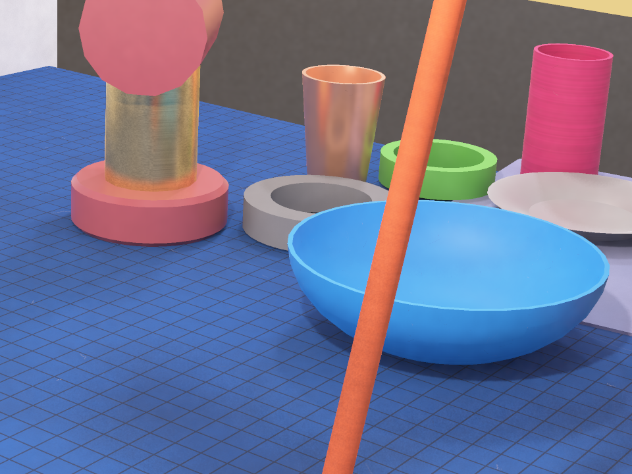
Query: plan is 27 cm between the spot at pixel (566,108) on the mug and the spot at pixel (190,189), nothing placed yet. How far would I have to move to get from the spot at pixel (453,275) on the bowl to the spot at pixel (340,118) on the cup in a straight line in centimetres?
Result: 21.9 cm
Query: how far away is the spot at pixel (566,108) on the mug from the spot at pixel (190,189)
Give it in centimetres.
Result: 34.1 cm
